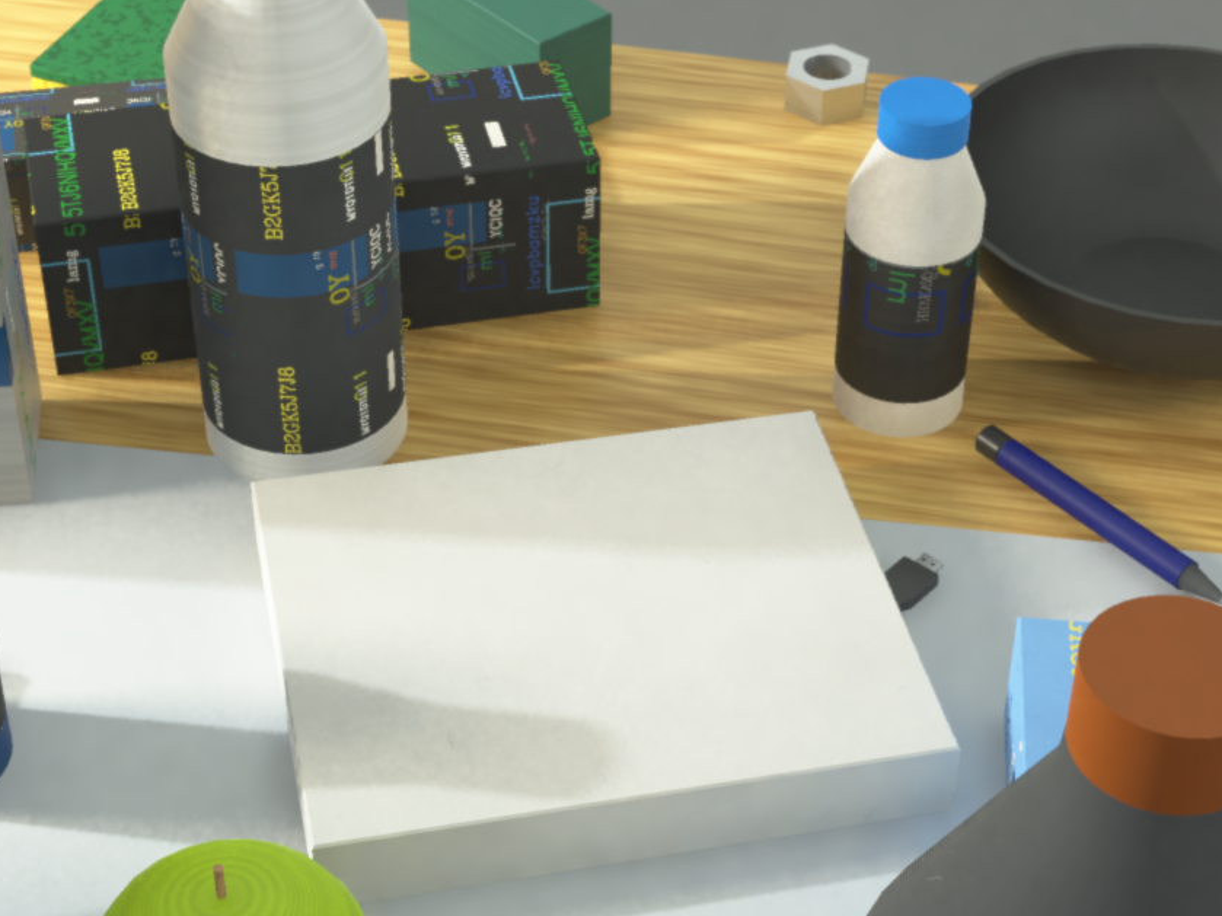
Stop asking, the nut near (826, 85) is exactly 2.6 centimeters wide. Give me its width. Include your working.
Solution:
Actual span: about 2.6 cm (from the question)
No estimate is needed, so the answer is 2.6 cm.
